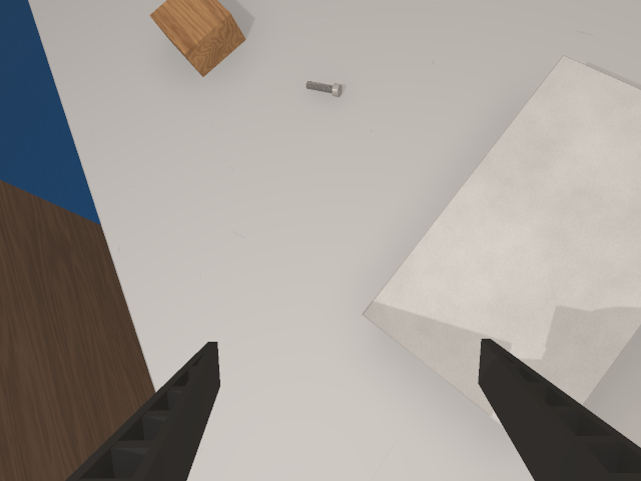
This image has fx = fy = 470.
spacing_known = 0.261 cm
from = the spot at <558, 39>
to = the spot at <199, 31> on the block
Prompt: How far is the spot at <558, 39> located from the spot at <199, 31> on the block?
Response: I think there's been a mix-up: it looks like 0.261 m, not 0.261 cm.

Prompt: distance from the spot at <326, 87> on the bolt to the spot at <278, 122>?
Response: ~0.044 m

